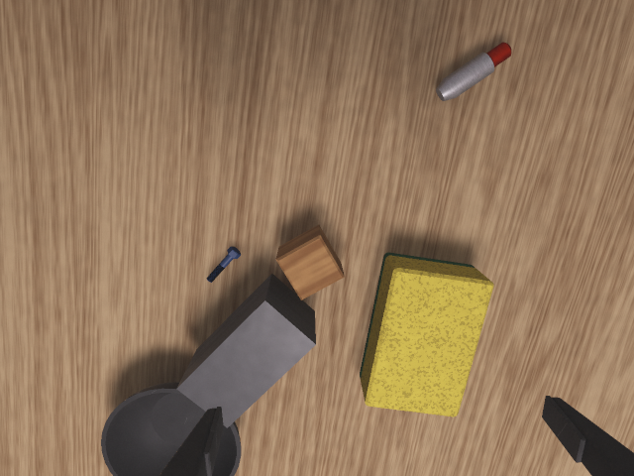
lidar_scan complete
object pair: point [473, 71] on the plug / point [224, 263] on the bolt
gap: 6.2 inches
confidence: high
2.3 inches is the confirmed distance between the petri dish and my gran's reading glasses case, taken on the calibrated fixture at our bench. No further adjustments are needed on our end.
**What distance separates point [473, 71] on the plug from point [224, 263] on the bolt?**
6.2 inches, as you mentioned.

